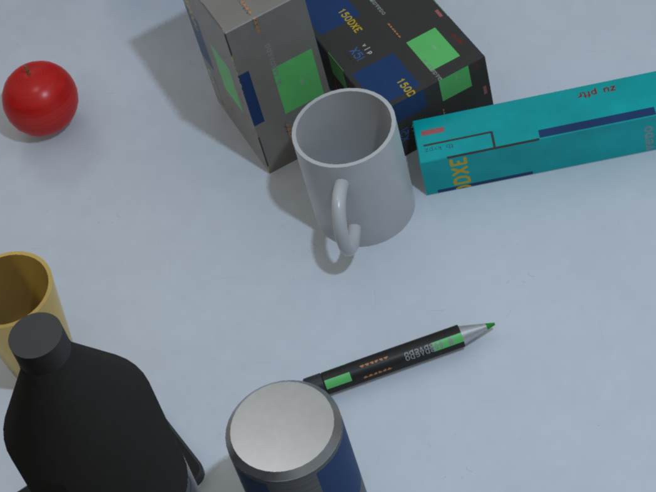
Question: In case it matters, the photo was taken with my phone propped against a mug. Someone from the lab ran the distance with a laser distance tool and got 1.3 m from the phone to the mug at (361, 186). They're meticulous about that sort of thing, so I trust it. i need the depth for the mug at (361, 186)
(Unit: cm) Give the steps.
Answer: Depth ≈ 130.0 cm (given)
There's nothing to calculate: the depth is 130.0 cm.
